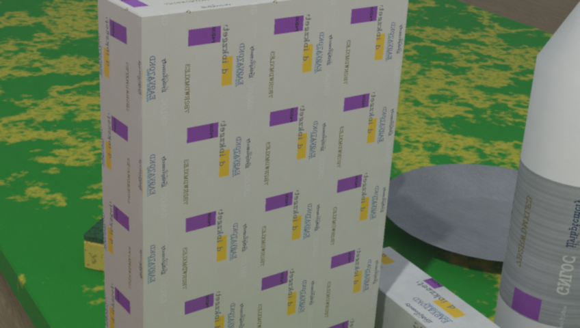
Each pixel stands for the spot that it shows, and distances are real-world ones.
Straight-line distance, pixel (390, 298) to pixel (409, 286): 0.025 m.
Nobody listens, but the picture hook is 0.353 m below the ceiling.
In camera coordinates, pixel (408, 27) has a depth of 1.664 m.
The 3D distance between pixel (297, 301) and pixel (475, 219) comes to 0.341 m.
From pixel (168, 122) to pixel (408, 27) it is 1.158 m.
